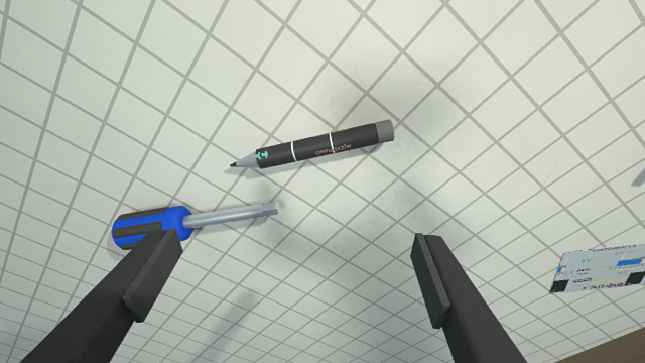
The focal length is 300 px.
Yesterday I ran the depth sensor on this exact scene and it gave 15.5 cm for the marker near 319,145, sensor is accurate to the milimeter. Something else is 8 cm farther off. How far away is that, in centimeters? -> 23.5
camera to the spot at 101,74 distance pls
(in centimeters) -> 14.7
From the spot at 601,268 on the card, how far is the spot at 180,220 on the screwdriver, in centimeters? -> 29.7
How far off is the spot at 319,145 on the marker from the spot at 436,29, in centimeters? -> 7.6
